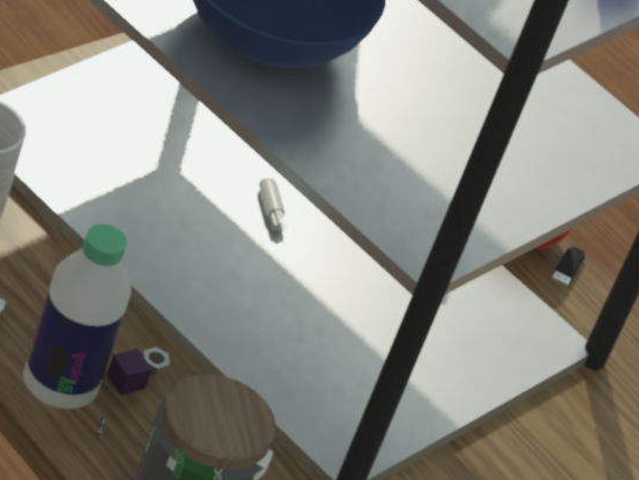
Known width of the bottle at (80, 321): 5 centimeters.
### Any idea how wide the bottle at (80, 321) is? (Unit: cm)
That's given as 5 centimeters.

